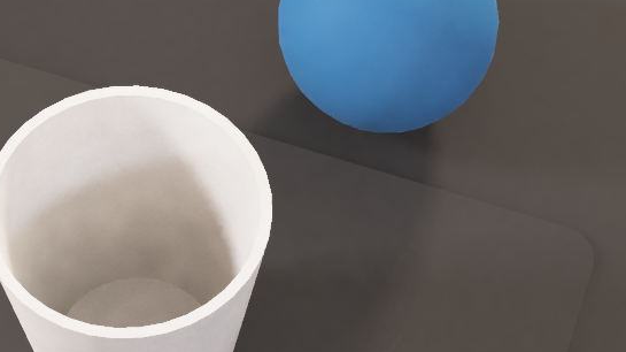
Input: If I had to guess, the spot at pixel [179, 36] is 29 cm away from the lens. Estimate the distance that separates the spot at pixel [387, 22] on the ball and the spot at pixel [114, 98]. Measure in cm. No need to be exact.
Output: 9 cm
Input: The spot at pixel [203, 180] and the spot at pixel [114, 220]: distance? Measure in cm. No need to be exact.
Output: 4 cm
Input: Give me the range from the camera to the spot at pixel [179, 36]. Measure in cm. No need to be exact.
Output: 75 cm
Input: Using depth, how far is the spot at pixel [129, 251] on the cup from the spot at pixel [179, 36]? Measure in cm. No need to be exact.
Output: 9 cm
